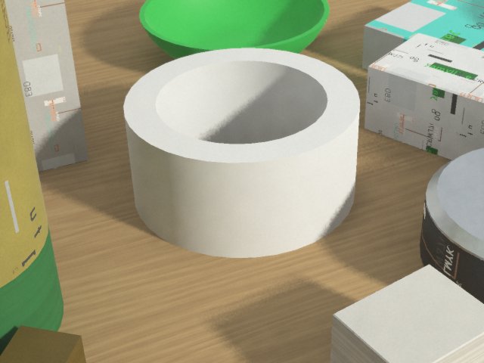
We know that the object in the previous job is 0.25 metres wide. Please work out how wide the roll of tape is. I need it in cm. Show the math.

Distance from the camera: about 36.7 cm
Edge pixels: (129, 152), (356, 152)
Span in pixels = 356 - 129 = 227 px
Focal length: about 850 px
True span = distance from the camera * span in pixels / focal length = 36.7 * 227 / 850 = 9.8 cm
